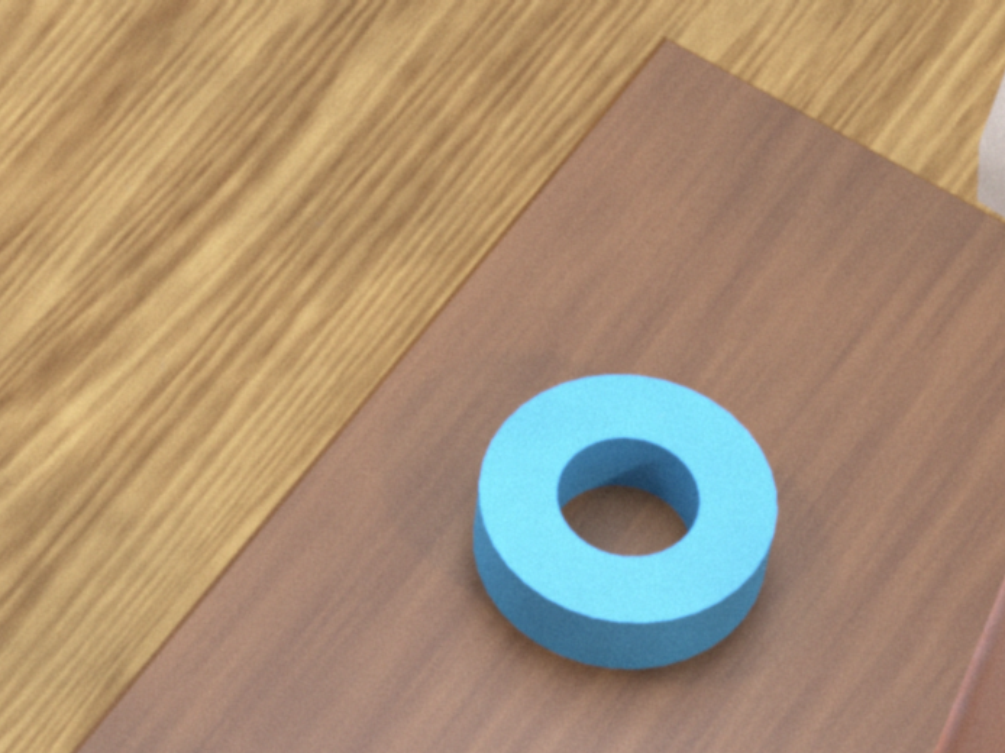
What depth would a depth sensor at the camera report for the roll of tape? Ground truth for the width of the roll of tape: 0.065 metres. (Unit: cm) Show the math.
True span = 6.5 cm (from the question)
Edge pixels: (478, 496), (769, 547)
Apparent span = sqrt((769 - 478)**2 + (547 - 496)**2) = 295 px
Focal length ~ 5290 px
Depth = focal length * true span / apparent span = 5290 * 6.5 / 295 = 116.6 cm
